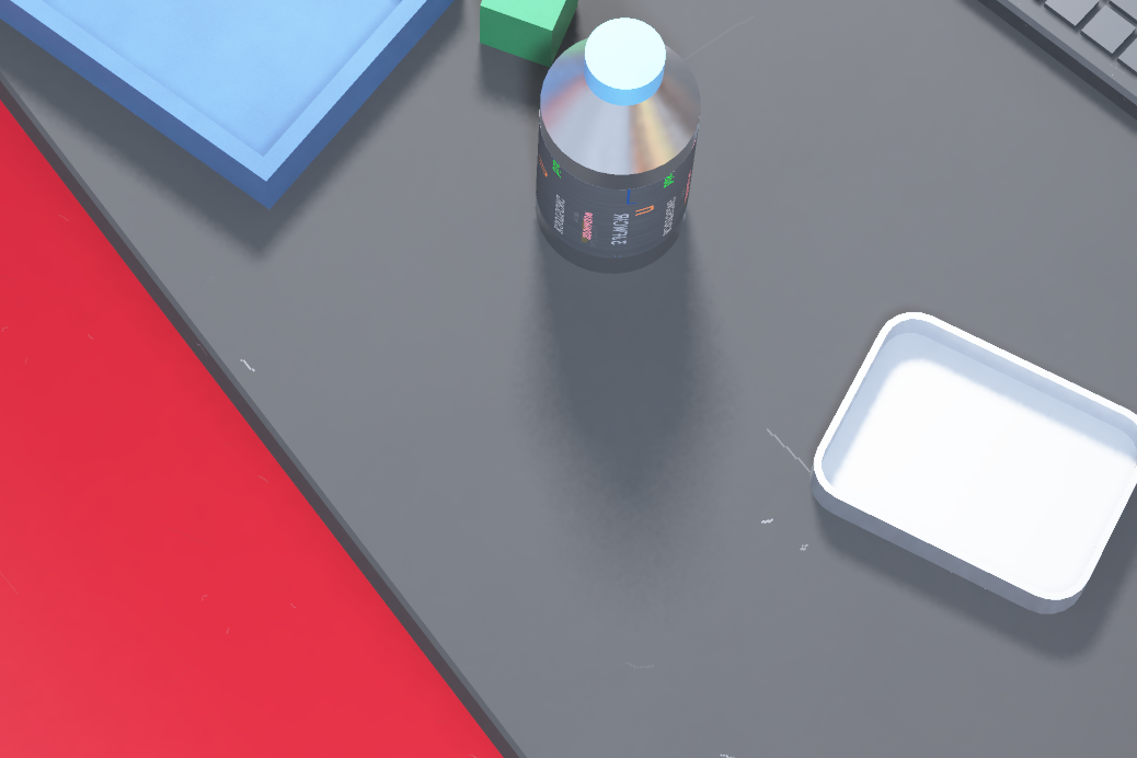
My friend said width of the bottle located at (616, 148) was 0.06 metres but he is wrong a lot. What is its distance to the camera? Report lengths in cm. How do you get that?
Physical size ≈ 5.9 cm
Edge pixels: (539, 135), (694, 156)
Size in the image = √((694 − 539)² + (156 − 135)²) = 156 px
Focal length ≈ 3420 px
Depth = focal length × physical size ÷ size in the image = 3420 × 5.9 ÷ 156 = 129.3 cm
